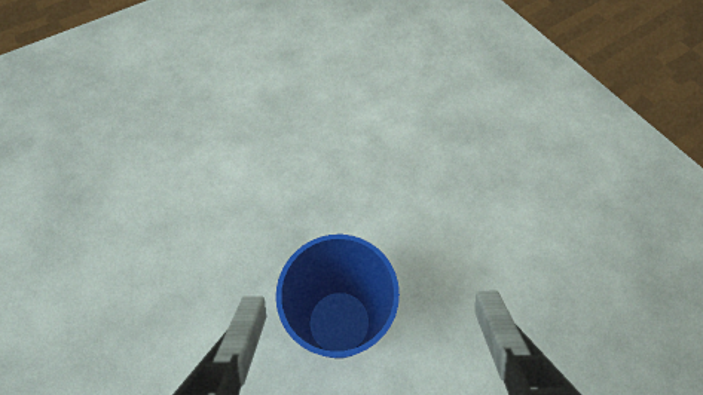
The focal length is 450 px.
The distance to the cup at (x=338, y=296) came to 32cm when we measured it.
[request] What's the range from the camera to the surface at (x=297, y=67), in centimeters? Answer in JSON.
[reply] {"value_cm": 42}
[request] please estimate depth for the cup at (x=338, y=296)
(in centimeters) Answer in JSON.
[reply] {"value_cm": 32}
